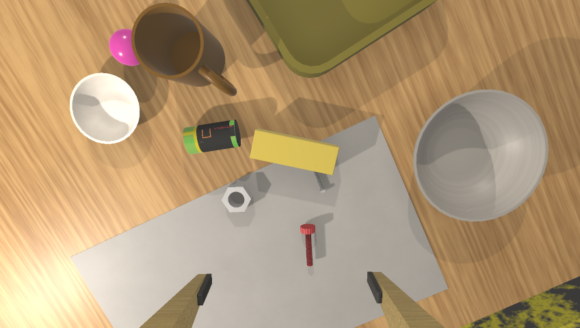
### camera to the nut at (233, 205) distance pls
39.8cm

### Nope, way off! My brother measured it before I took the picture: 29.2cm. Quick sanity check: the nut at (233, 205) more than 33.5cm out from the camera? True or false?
False

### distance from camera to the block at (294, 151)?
26.7cm

